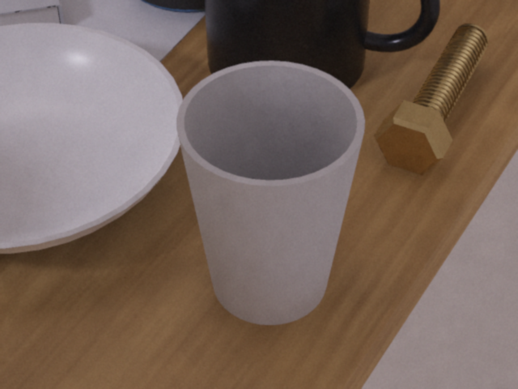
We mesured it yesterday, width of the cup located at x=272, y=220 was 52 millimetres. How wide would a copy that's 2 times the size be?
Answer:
104 millimetres
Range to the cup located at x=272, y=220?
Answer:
329 millimetres
